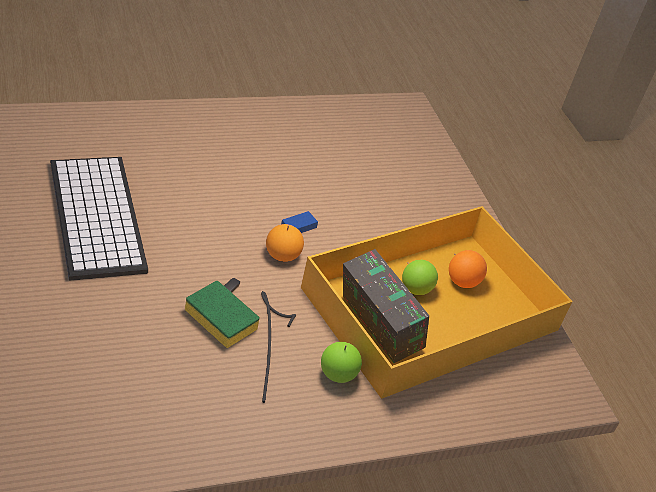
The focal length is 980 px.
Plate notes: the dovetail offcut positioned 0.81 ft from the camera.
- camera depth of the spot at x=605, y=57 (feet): 10
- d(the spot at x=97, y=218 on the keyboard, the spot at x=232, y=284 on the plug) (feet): 1
